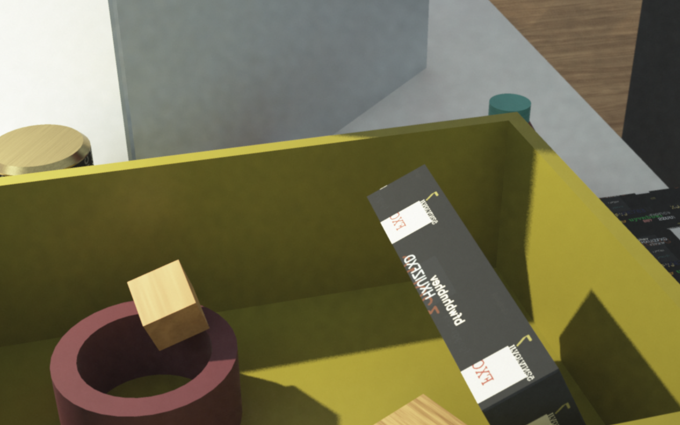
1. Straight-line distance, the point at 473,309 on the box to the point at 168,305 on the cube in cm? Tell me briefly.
About 18.4 centimetres apart.
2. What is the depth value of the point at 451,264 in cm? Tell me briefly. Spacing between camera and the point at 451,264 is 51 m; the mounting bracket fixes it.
Roughly 51.4 centimetres. The 51 m figure must have the wrong number or unit.
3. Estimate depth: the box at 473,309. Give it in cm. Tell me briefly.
Roughly 48.5 centimetres from the viewpoint.
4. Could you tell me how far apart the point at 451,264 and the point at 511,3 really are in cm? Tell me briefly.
Close to 325.4 centimetres.
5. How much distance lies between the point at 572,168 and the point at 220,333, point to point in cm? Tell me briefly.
Approximately 39.4 centimetres.
